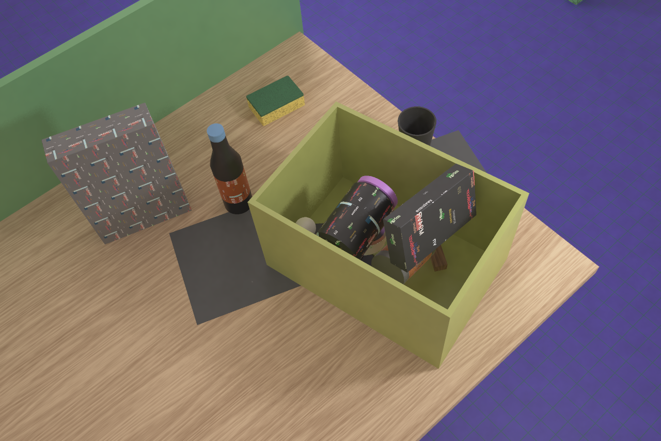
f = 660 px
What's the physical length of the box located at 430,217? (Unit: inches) 7.4
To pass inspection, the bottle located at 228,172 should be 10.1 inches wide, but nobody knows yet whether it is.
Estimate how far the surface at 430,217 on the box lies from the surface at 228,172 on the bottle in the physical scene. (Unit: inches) 15.8
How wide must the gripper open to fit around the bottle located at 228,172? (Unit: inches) 2.3
